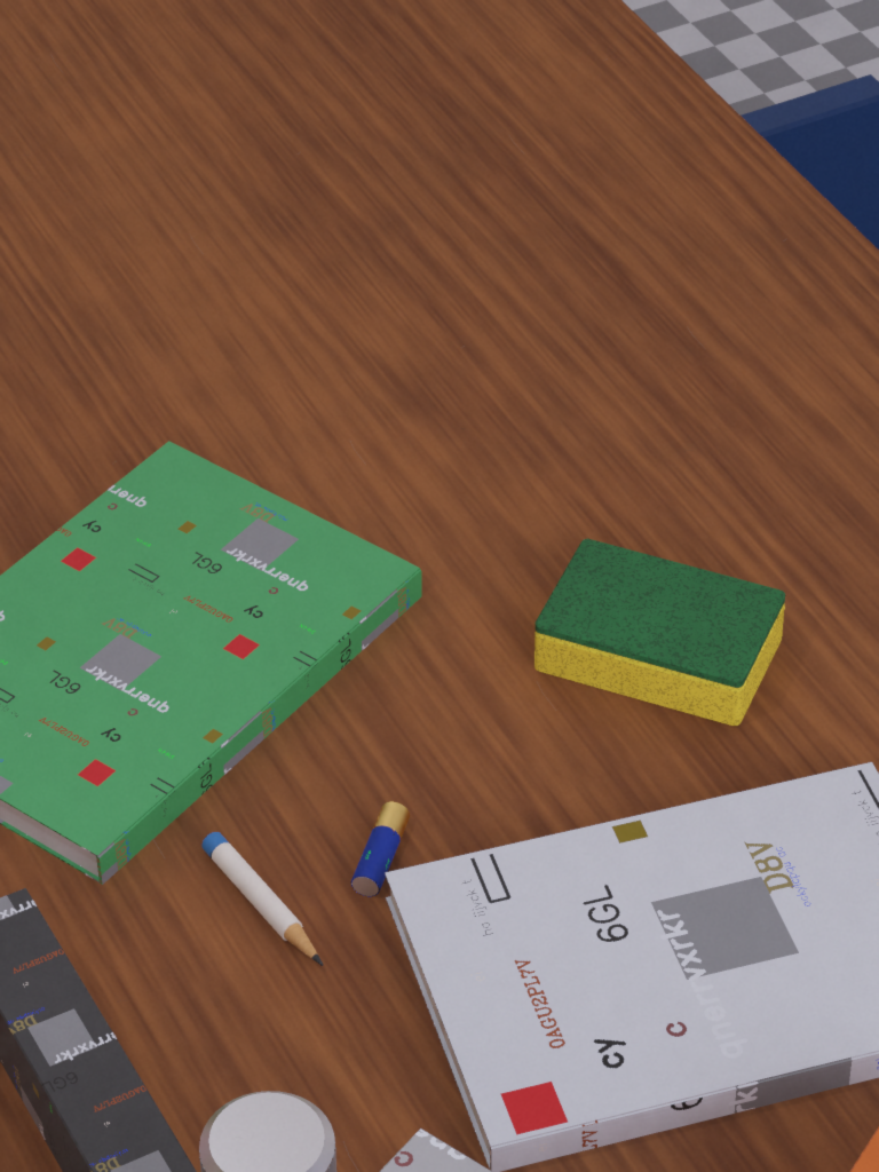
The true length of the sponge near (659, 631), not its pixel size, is 0.11 metres.
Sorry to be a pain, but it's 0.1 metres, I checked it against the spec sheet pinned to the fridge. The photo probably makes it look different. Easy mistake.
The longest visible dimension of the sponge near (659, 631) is 0.1 metres.
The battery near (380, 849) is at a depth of 1.36 metres.
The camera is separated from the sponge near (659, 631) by 1.43 metres.
